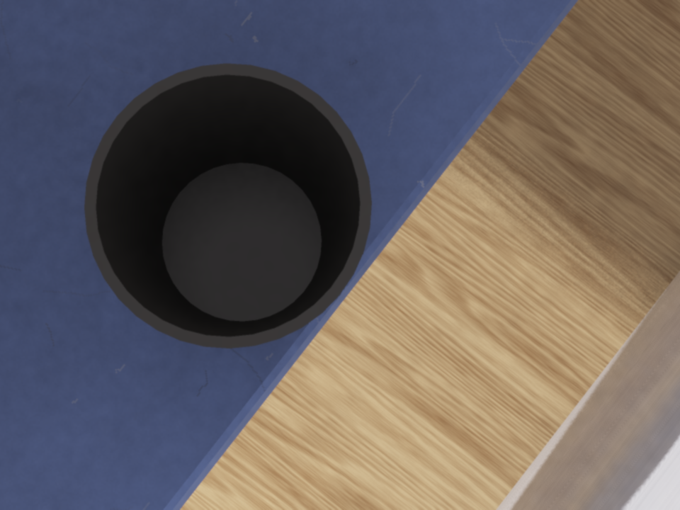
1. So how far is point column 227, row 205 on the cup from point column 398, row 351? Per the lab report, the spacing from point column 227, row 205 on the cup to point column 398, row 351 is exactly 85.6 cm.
85.6 cm
